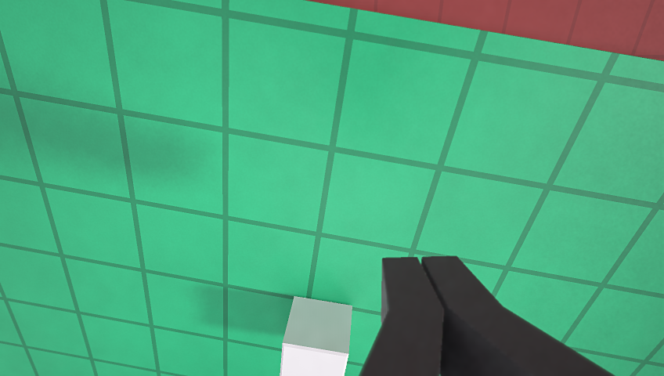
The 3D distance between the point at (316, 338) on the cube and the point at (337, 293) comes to 2.5 centimeters.
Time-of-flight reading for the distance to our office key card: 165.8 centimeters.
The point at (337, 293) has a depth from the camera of 19.1 centimeters.
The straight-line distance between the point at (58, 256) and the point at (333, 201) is 14.8 centimeters.
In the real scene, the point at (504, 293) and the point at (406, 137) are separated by 9.2 centimeters, point to point.
